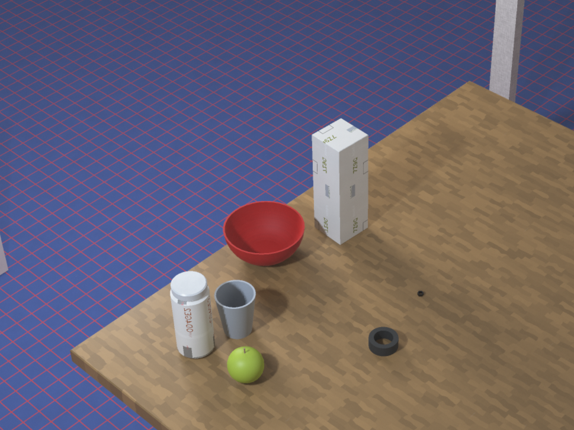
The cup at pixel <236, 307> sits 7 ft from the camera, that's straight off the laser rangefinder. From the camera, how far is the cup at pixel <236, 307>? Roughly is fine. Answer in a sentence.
No need to estimate: it's 7 ft.

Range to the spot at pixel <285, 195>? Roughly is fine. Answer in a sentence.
The depth is 13 ft.

